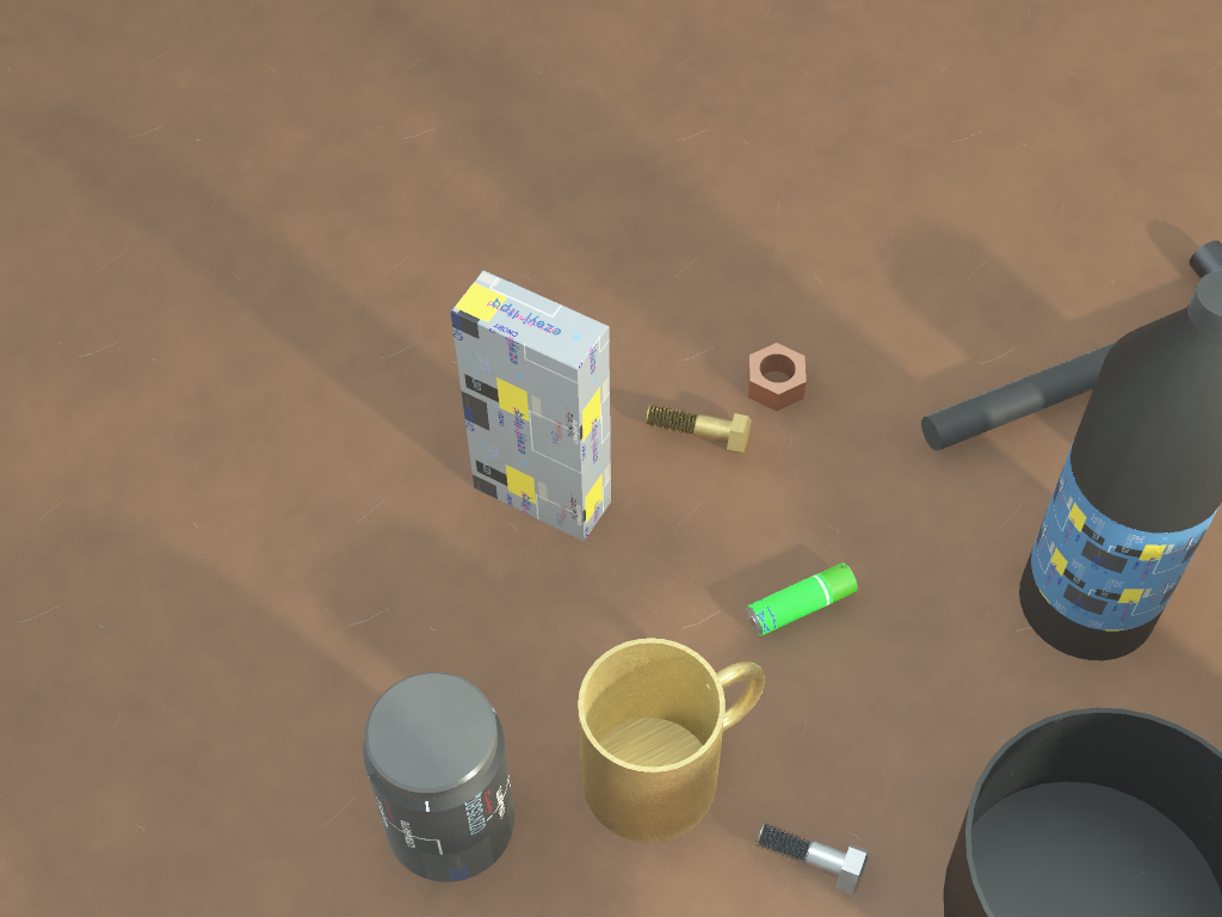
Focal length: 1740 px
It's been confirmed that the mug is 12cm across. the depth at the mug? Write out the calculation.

Actual size = 12.0 cm (as stated)
Edge pixels: (579, 700), (719, 764)
Size in pixels = √((719 − 579)² + (764 − 700)²) = 154 px
Distance from the camera = focal length × actual size / size in pixels = 1740 × 12.0 / 154 = 135.6 cm
